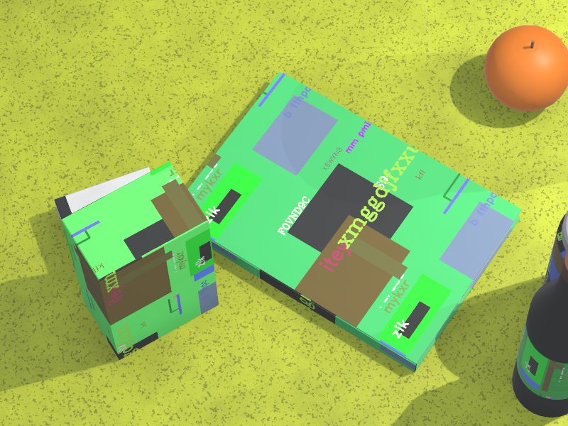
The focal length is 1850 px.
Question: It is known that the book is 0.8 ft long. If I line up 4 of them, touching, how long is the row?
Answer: 3.2 ft.

